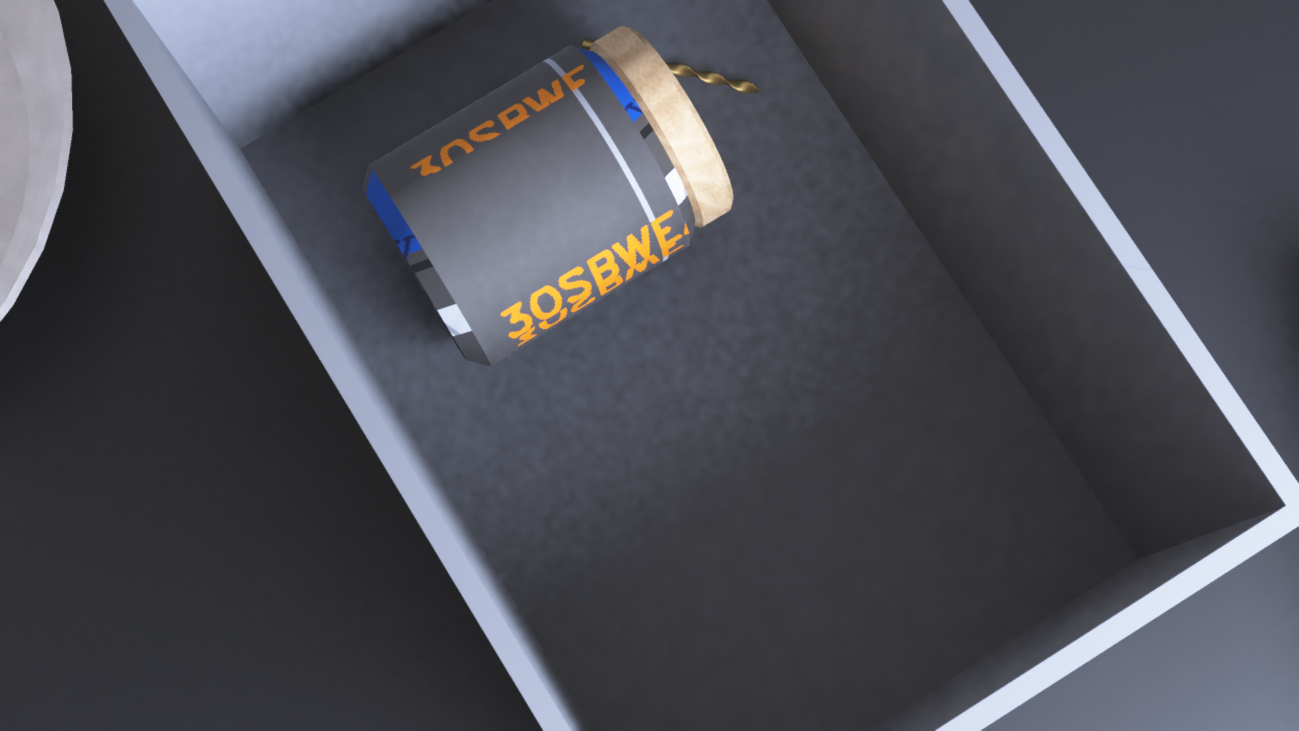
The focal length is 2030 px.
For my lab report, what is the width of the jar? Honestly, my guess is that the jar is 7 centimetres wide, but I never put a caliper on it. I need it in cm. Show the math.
Distance: about 64.2 cm
Edges: (413, 275), (694, 106)
Size in the image = sqrt((694 - 413)^2 + (275 - 106)^2) = 328 px
Actual size = distance * size in the image / focal length = 64.2 * 328 / 2030 = 10.4 cm
